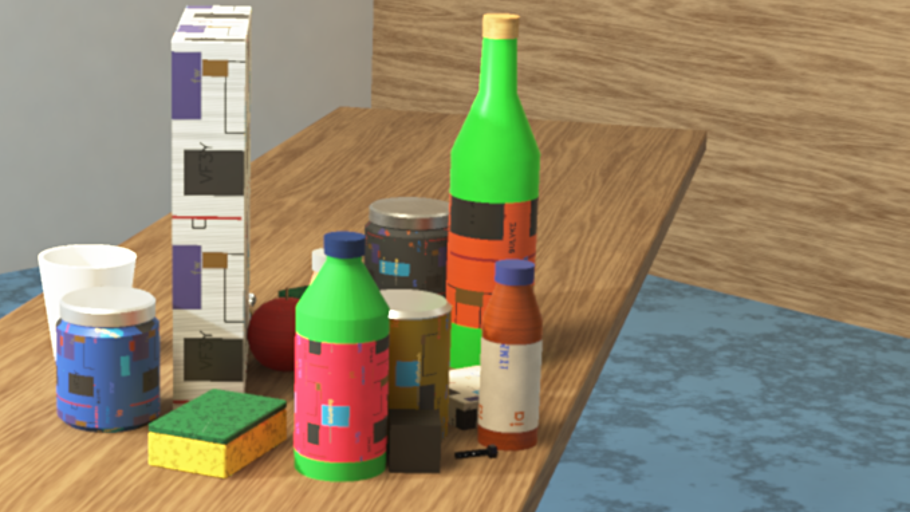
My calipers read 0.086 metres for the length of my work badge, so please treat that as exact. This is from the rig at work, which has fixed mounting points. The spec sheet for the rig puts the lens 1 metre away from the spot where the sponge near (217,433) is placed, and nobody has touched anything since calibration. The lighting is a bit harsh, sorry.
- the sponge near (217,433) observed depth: 1 metre.
